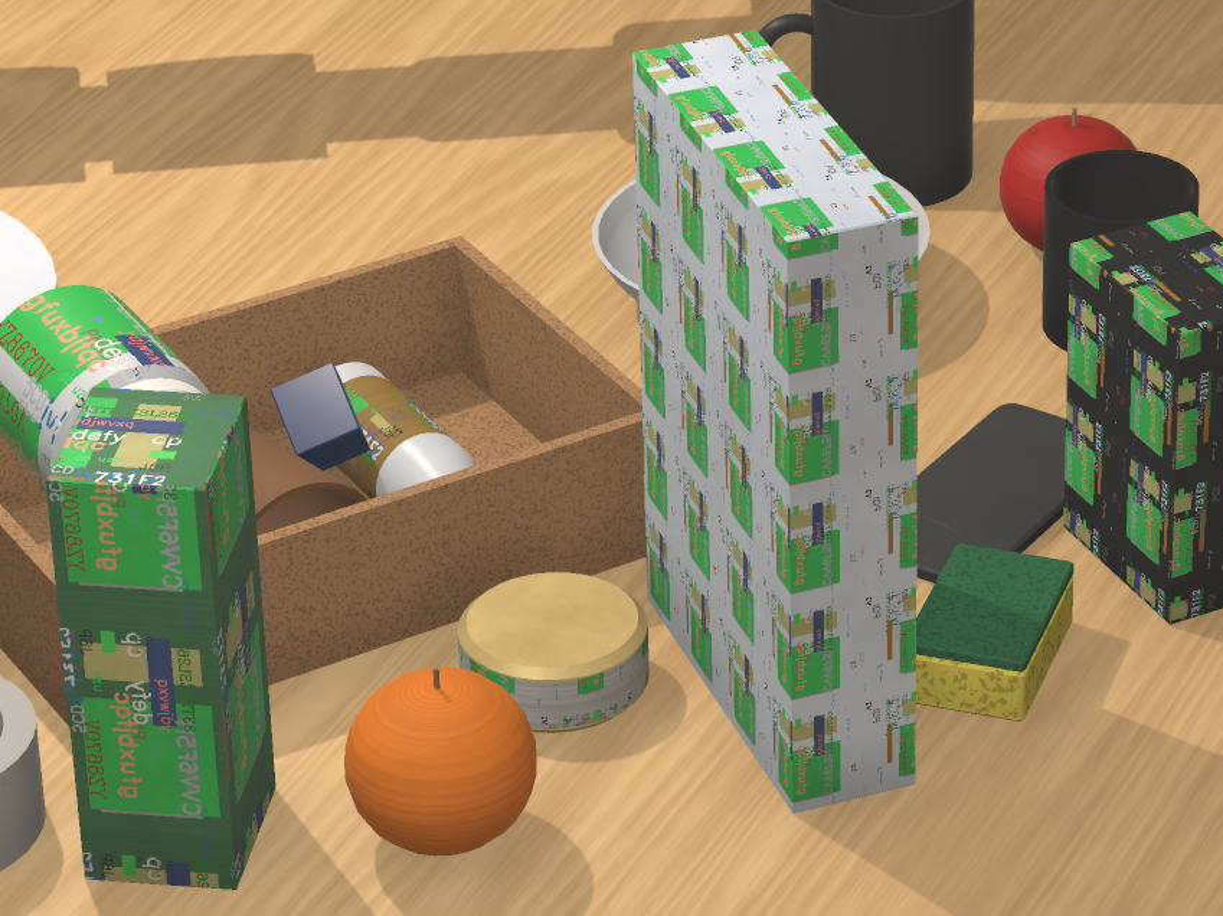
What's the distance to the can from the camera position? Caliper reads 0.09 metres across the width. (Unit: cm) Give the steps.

Physical size ~ 9.0 cm (from the question)
Edges: (458, 656), (647, 648)
Size in pixels = sqrt((647 - 458)**2 + (656 - 648)**2) = 189 px
Focal length ~ 4900 px
Distance = focal length * physical size / size in pixels = 4900 * 9.0 / 189 = 233.3 cm
